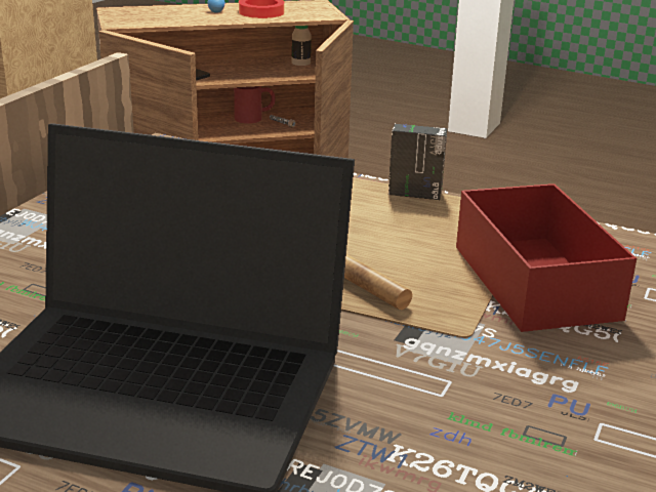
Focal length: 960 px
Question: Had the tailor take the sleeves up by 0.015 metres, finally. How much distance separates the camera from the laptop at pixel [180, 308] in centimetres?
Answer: The distance from the camera to the laptop at pixel [180, 308] is 98.6 centimetres.

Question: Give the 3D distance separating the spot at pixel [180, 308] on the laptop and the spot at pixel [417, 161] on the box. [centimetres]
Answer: Measured point to point, the spot at pixel [180, 308] on the laptop and the spot at pixel [417, 161] on the box are 45.2 centimetres apart.

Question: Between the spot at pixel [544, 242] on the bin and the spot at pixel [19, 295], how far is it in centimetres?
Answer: The vector from the spot at pixel [544, 242] on the bin to the spot at pixel [19, 295] has a length of 63.1 centimetres.

